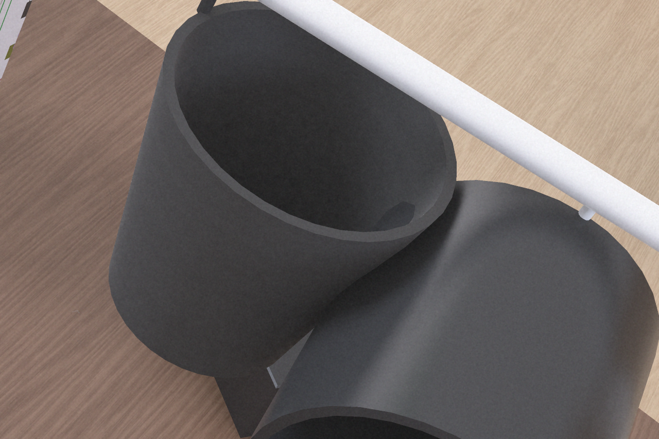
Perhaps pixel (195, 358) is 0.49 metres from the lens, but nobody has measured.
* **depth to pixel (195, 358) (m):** 0.396
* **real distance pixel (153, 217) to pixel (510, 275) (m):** 0.09
